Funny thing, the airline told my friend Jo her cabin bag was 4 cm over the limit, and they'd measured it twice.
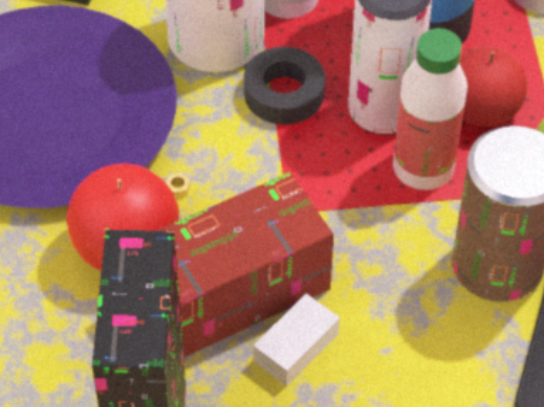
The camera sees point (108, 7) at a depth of 133 cm.
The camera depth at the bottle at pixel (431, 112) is 115 cm.
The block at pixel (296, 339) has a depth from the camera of 112 cm.
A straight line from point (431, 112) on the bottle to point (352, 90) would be 10 cm long.
